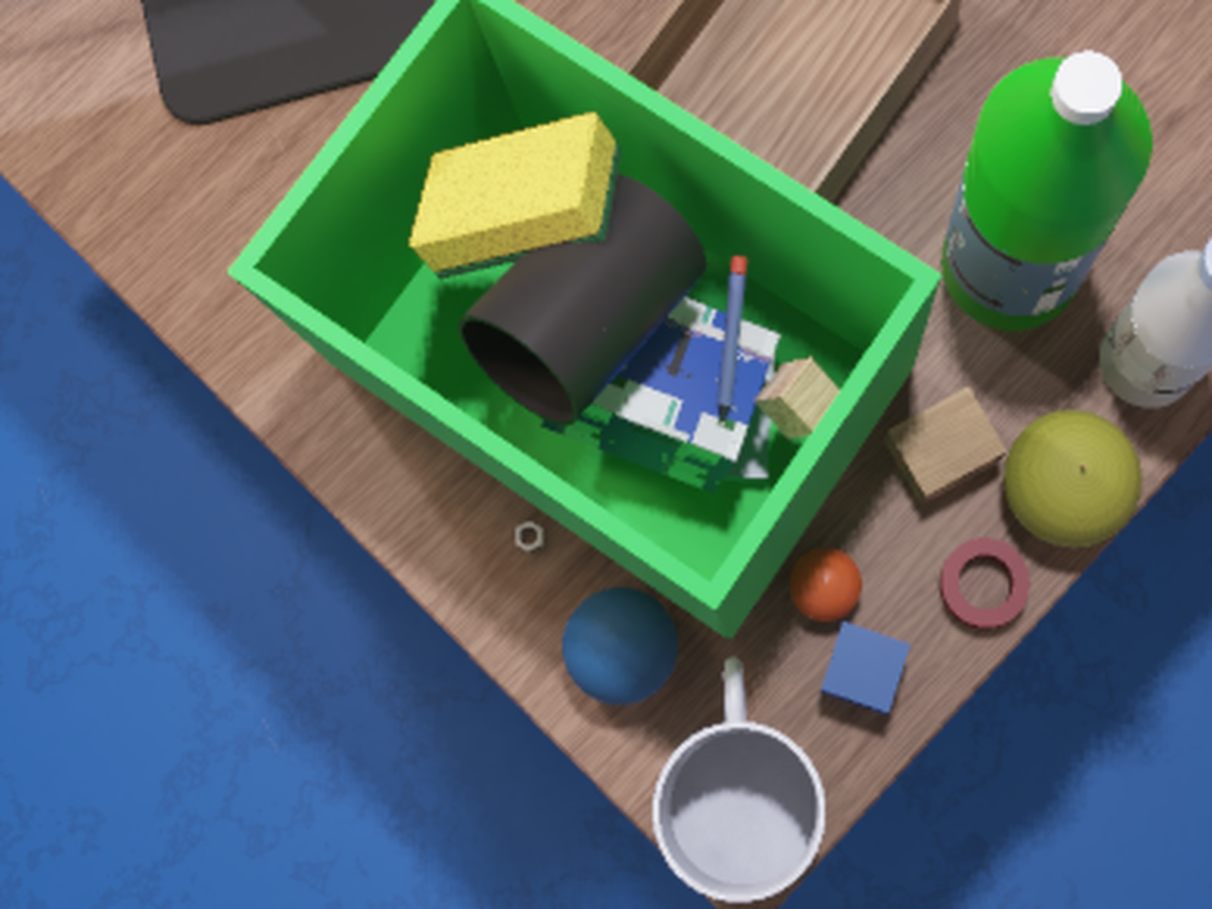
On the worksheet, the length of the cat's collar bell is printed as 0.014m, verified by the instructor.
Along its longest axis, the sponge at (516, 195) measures 0.109m.
